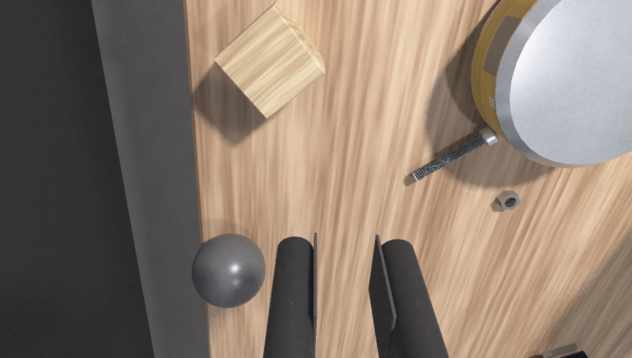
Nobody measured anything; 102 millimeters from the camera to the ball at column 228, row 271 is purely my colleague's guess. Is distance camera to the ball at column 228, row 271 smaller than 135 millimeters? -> nope
